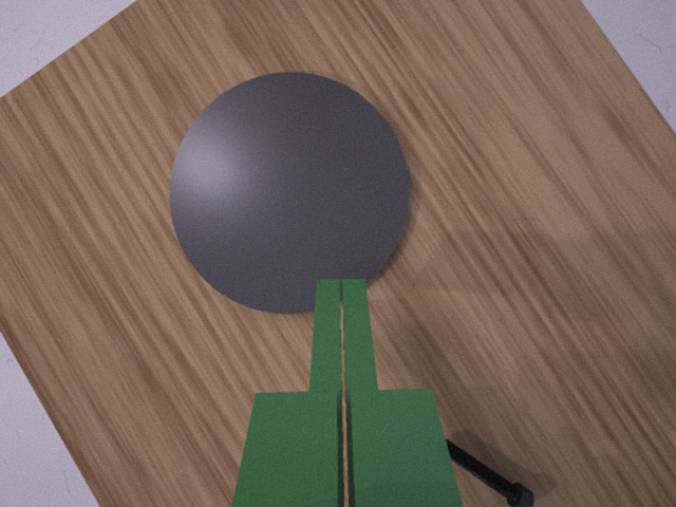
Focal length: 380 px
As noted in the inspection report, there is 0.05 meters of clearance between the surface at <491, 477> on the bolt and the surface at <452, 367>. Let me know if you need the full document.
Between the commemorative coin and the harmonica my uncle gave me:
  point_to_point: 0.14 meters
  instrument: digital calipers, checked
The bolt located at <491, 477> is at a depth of 0.17 meters.
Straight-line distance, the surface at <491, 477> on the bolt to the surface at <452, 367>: 0.05 meters.
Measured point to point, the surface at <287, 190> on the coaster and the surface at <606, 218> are 0.15 meters apart.
